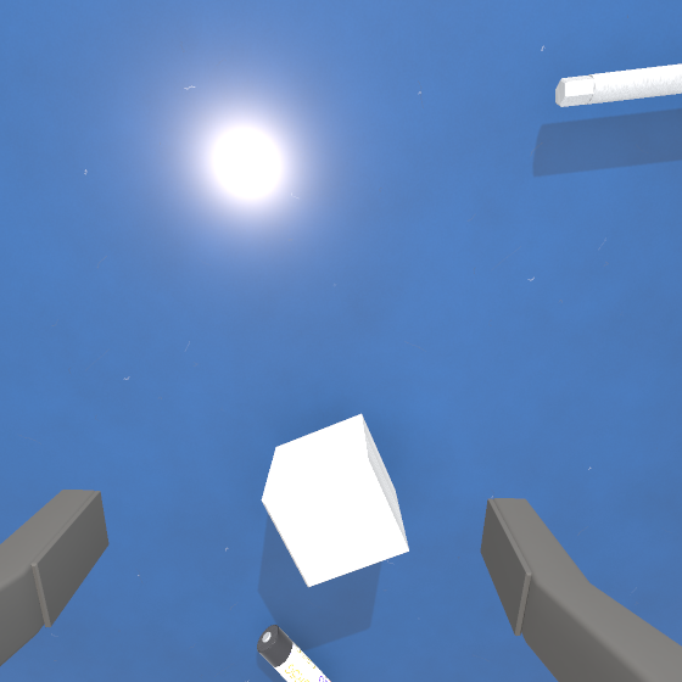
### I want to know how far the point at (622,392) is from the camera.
0.197 m.

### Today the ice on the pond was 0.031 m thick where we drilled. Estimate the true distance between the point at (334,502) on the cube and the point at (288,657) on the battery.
0.119 m.

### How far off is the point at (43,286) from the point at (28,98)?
0.073 m.

